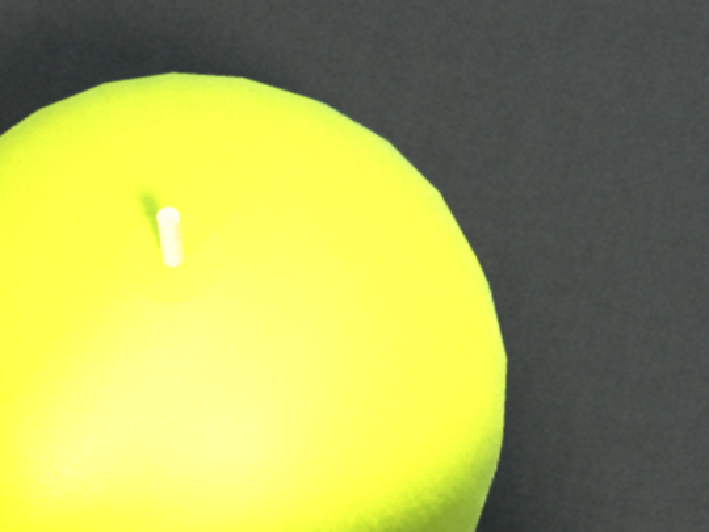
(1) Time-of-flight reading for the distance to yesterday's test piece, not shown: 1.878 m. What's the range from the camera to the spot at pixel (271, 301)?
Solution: It's 0.276 m away.
